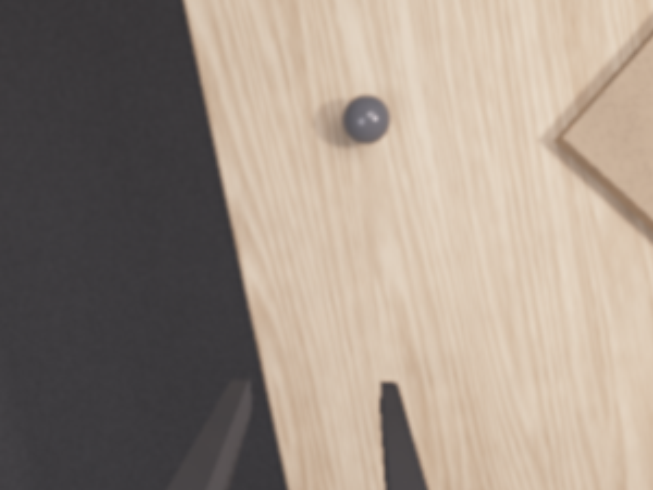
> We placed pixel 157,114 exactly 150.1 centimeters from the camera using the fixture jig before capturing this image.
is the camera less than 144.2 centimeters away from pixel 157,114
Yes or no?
No
